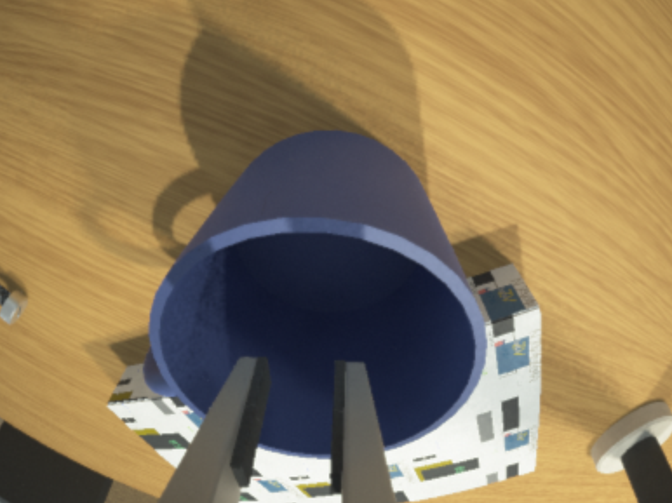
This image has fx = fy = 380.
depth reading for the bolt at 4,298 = 17.6 cm
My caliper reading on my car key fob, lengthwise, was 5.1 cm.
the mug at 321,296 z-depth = 17.4 cm
